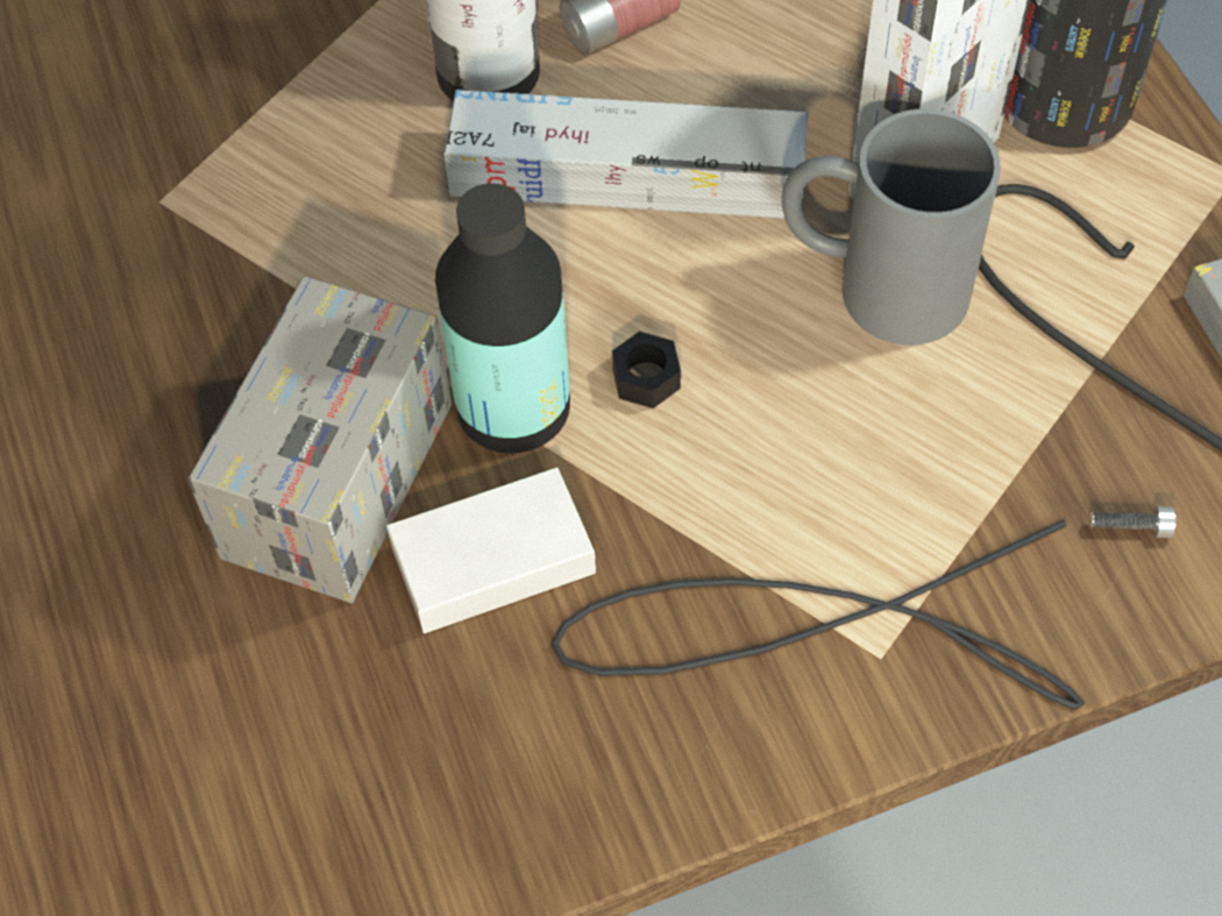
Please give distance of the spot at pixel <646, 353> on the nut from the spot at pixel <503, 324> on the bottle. roughly 131mm
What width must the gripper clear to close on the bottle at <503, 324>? roughly 55mm
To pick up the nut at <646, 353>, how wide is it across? roughly 34mm
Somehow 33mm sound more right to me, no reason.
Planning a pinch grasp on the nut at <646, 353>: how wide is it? roughly 34mm
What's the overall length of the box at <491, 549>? roughly 87mm
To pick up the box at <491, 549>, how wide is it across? roughly 54mm
